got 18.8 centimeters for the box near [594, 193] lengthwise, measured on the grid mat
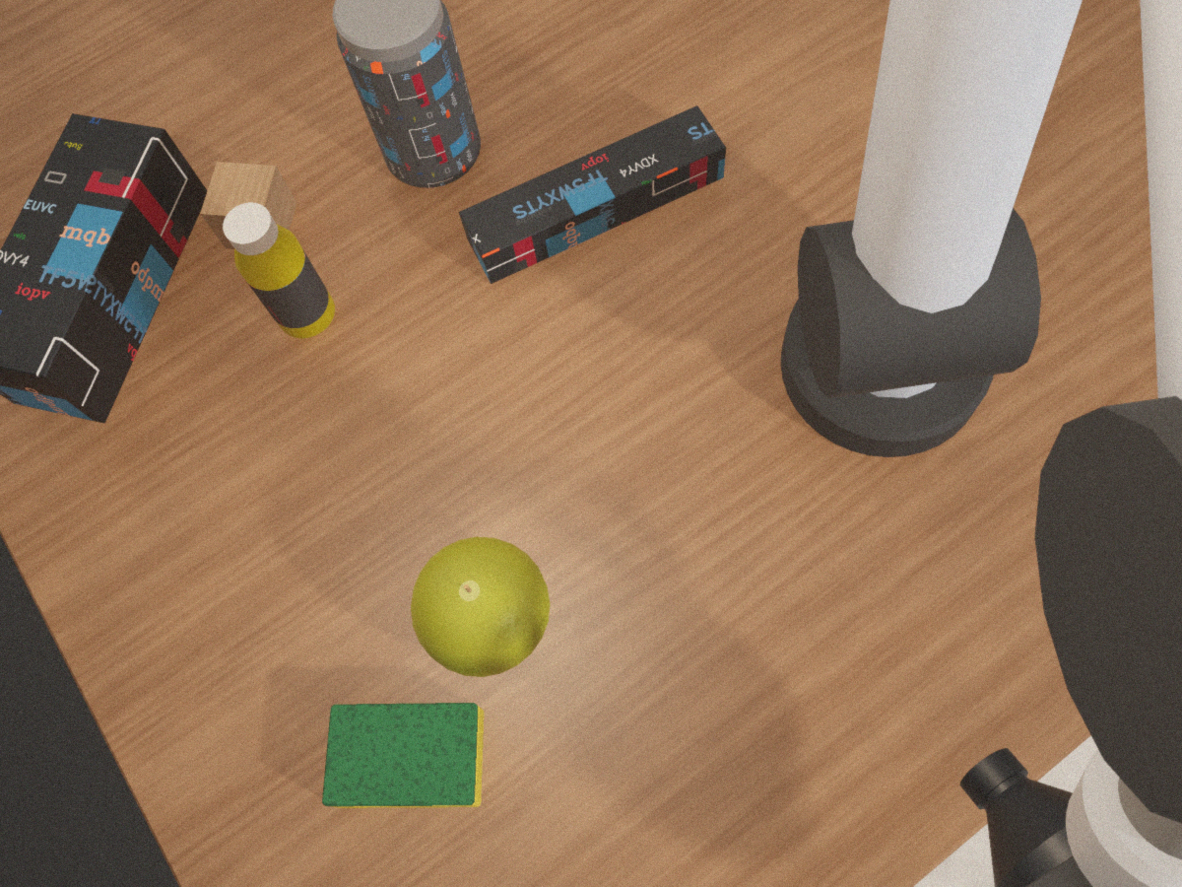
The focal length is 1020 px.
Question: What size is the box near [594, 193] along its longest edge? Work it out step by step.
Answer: Physical size ≈ 18.8 cm (from the question)
No estimate is needed, so the answer is 18.8 cm.
